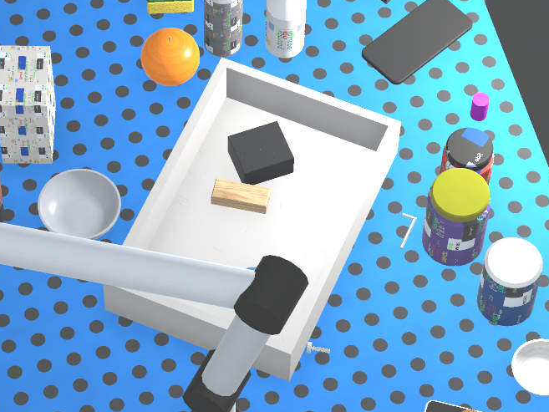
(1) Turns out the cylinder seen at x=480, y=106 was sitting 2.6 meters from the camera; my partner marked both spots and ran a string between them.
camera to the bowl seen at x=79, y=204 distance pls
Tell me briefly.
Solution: Seen from the camera, the bowl seen at x=79, y=204 lies at a depth of 2.56 meters.
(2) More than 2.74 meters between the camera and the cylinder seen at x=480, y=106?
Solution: no
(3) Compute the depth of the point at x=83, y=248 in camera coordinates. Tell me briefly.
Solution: The distance between the lens and the point at x=83, y=248 is 2.14 meters.
